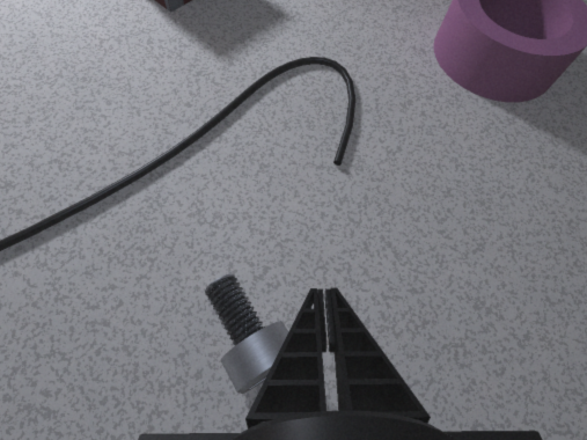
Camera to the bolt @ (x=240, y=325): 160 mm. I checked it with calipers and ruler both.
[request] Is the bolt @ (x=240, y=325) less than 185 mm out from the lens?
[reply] Yep
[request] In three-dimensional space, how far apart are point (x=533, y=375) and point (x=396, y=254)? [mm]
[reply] About 85 mm
